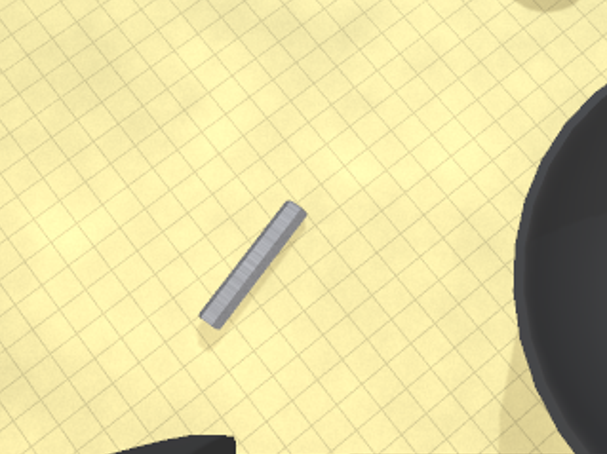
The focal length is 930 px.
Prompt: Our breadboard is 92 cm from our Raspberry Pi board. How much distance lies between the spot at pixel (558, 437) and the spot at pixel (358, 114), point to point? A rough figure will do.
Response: 13 cm

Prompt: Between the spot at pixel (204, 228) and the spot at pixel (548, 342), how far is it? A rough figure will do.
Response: 13 cm

